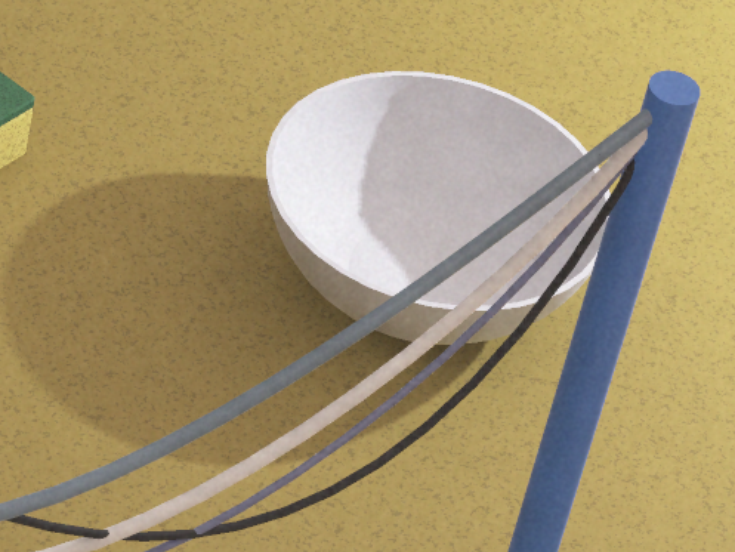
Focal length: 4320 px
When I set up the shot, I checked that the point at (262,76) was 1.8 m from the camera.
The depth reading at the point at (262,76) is 1.8 m.
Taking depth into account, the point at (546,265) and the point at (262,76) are 0.16 m apart.
